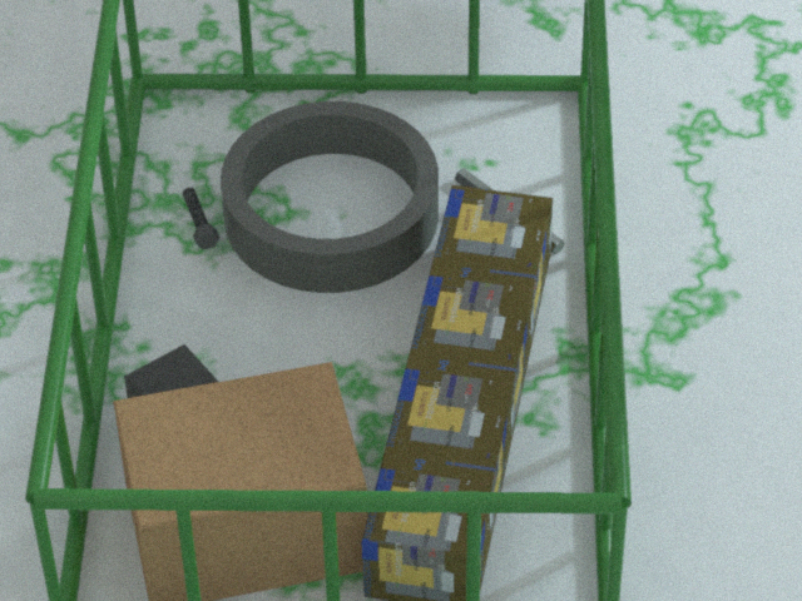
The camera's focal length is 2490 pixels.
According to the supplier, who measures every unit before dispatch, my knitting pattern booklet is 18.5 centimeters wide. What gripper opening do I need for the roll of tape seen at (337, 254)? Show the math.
Depth ~ 106.3 cm
Endpoints: (222, 197), (437, 197)
Size in pixels = 437 - 222 = 215 px
Physical size = depth * size in pixels / focal length = 106.3 * 215 / 2490 = 9.2 cm
